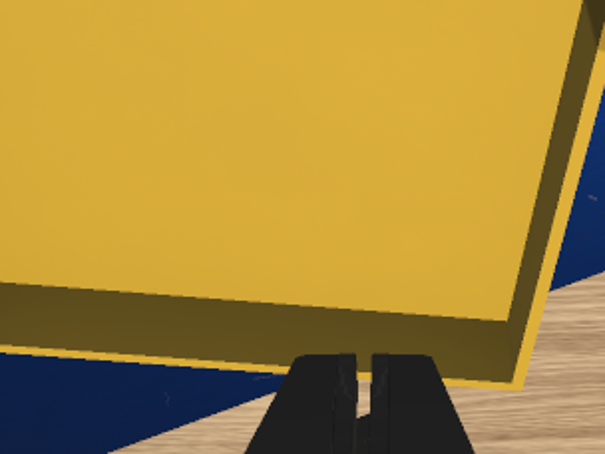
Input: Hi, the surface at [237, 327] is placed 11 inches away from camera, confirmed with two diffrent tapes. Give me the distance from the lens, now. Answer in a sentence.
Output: It's 11 inches.
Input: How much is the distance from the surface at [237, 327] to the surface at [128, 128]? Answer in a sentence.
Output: I get 2.7 inches.
